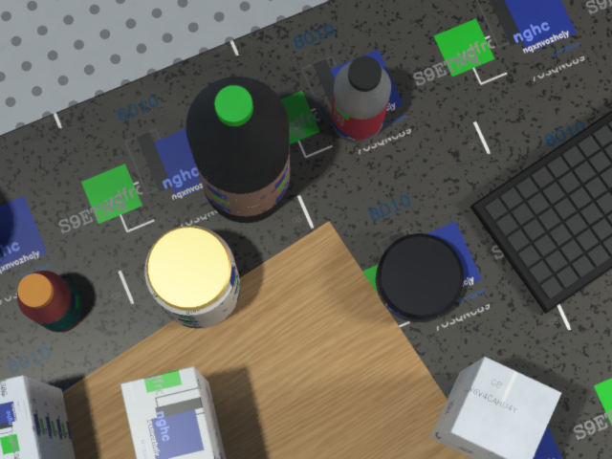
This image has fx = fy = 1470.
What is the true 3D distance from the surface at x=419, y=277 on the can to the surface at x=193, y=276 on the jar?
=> about 0.24 meters
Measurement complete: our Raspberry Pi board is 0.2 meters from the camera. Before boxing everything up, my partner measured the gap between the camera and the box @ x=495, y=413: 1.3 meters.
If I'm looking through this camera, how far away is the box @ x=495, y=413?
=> 1.3 meters
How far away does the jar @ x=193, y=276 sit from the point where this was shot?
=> about 1.37 meters
